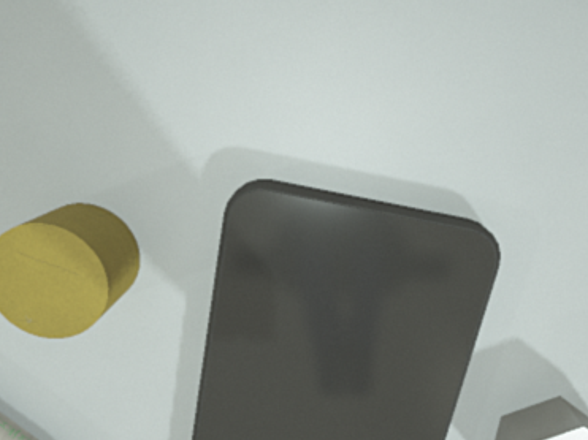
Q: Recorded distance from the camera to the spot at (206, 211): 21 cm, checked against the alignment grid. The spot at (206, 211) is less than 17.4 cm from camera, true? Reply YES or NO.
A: NO
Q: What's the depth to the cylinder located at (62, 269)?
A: about 18.3 cm
